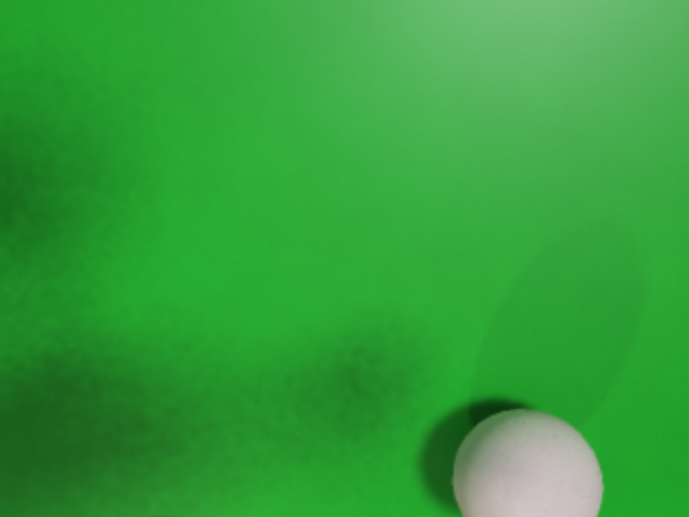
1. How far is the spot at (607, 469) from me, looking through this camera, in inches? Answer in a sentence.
I'd estimate 9.8 in.
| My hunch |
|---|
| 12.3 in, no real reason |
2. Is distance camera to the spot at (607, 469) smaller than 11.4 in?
Yes.
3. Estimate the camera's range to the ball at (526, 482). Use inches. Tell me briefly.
Somewhere near 8.2 in.
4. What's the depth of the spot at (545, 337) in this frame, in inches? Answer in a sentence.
It's roughly 9.3 in from the lens.
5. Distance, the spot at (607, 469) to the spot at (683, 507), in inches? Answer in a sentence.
It's about 1.1 in.
